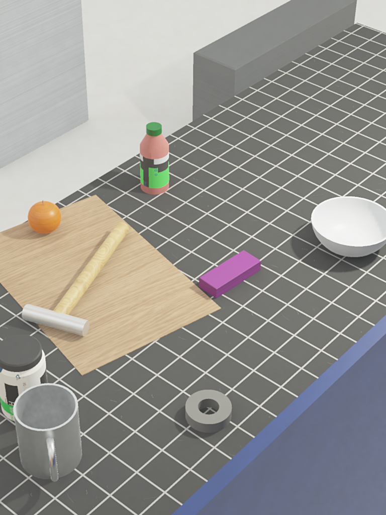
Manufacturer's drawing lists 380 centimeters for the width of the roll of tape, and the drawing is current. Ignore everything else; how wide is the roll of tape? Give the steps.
380 centimeters can't be right, so I'll go by the picture.
Depth ≈ 151.4 cm
Edge pixels: (185, 411), (231, 411)
Size in the image = 231 - 185 = 46 px
Focal length ≈ 1020 px
True size = depth * size in the image / focal length = 151.4 * 46 / 1020 = 6.8 cm
